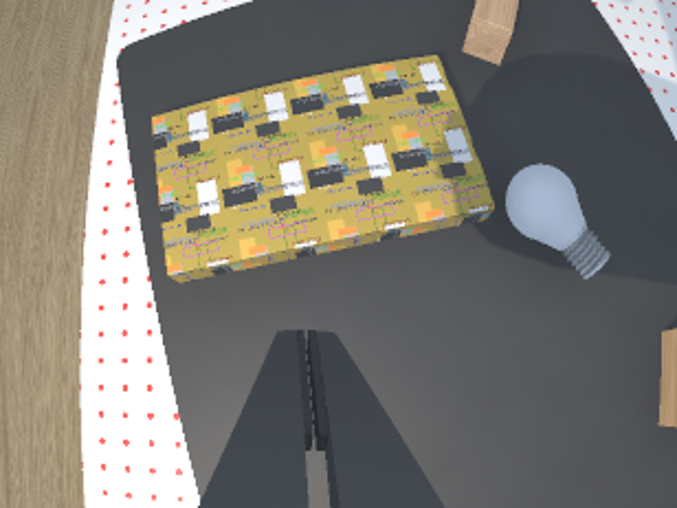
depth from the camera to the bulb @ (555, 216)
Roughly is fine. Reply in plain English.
The distance between the lens and the bulb @ (555, 216) is 28 cm.
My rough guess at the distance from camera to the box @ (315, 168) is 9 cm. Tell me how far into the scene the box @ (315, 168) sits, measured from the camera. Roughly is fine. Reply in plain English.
Relative to the camera, the box @ (315, 168) sits at a depth of 31 cm.
